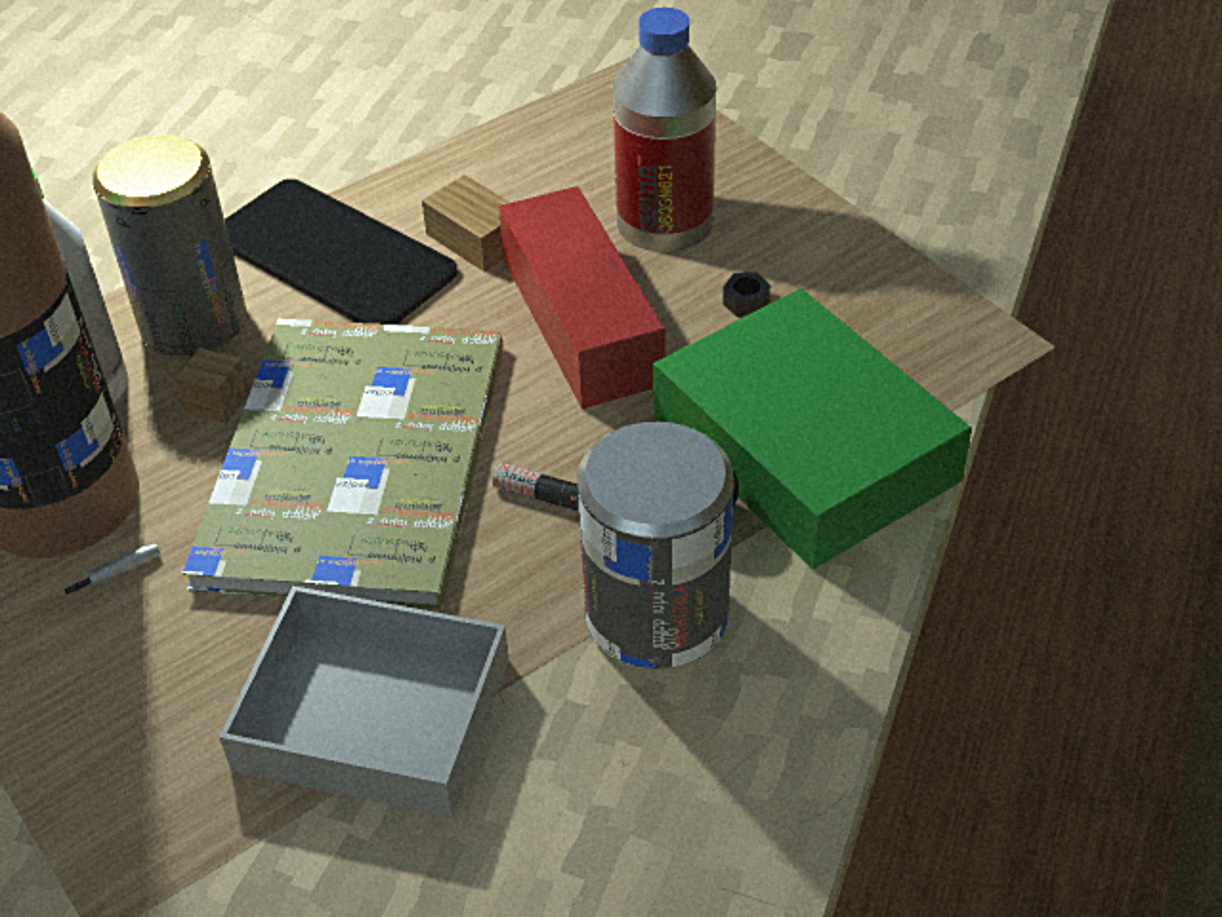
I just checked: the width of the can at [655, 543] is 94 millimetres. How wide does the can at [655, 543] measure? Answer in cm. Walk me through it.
Real span ≈ 9.4 cm, as given
No estimate is needed, so the answer is 9.4 cm.
